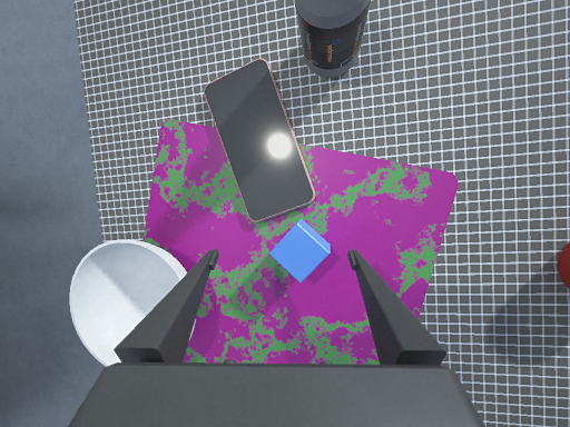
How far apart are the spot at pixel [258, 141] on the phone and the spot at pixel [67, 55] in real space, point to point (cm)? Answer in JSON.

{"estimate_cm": 127.3}

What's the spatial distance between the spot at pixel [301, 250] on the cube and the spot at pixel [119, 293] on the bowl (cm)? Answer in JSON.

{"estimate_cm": 23}

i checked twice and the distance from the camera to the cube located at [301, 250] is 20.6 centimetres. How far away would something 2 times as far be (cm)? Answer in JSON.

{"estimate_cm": 41.2}

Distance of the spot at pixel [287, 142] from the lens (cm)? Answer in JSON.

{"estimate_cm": 23.2}

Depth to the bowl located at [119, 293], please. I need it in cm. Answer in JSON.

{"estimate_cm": 27.6}

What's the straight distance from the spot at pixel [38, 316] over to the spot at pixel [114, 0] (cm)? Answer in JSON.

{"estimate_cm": 141.8}

